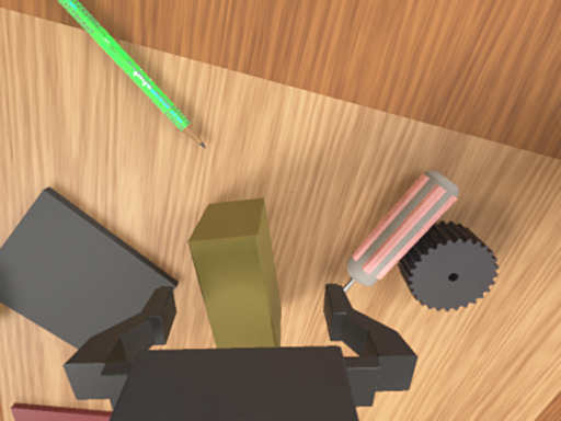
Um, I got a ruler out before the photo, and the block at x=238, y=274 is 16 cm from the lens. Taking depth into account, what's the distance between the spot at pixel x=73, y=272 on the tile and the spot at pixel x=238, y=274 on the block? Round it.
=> 12 cm
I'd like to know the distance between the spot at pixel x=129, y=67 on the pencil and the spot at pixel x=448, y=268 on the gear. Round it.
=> 20 cm
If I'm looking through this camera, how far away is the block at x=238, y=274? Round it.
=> 16 cm
